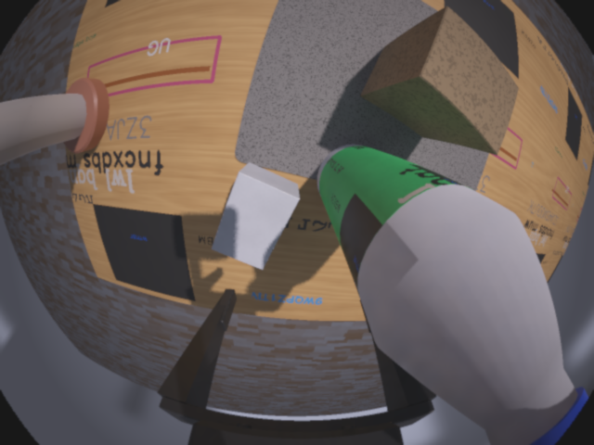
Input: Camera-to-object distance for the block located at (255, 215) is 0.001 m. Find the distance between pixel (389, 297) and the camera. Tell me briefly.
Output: Roughly 0.05 m from the viewpoint.
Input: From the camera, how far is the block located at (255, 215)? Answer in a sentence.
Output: 0.001 m can't be right. It looks like about 0.16 m.
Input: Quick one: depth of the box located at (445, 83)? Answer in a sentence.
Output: It's 0.07 m away.
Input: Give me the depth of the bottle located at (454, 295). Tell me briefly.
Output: Around 0.04 m.
